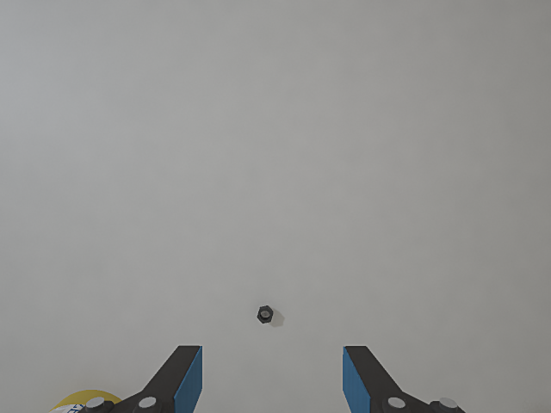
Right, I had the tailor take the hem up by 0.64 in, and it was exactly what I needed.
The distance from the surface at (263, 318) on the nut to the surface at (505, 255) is 6.5 in.
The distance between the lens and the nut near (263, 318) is 7.7 in.
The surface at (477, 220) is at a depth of 7.6 in.
